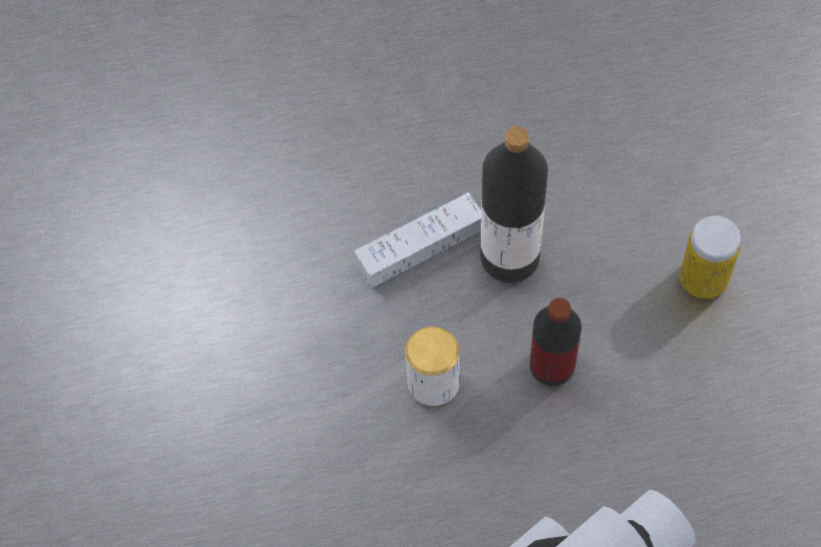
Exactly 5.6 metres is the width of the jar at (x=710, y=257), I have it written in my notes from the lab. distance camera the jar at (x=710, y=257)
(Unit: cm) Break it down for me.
5.6 metres can't be right, so I'll go by the picture.
Real span: about 7.0 cm
Edge pixels: (687, 249), (734, 265)
Span in the image = sqrt((734 - 687)^2 + (265 - 249)^2) = 50 px
Focal length: about 1520 px
Depth = focal length * real span / span in the image = 1520 * 7.0 / 50 = 212.8 cm
